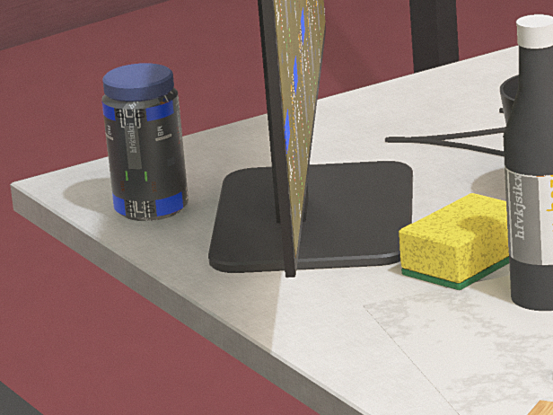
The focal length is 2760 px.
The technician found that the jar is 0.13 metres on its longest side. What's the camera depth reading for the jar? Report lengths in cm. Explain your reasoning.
Actual size ≈ 13.0 cm (from the question)
Edge pixels: (136, 63), (153, 220)
Apparent size = √((153 - 136)² + (220 - 63)²) = 158 px
Depth = focal length · actual size / apparent size = 2760 · 13.0 / 158 = 227.1 cm
